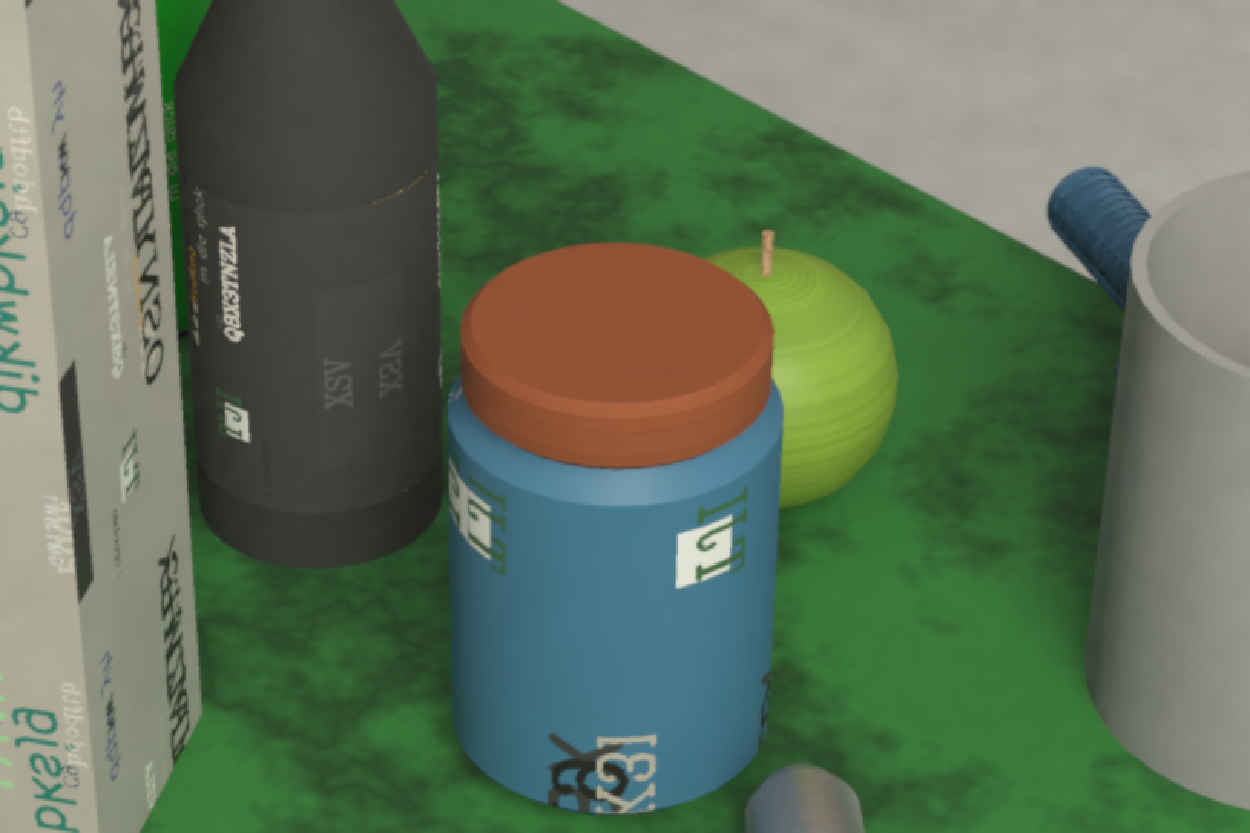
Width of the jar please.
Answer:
63 millimeters
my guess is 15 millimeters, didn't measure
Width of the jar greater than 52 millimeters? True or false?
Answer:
true
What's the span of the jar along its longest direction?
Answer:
113 millimeters
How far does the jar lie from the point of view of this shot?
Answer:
680 millimeters
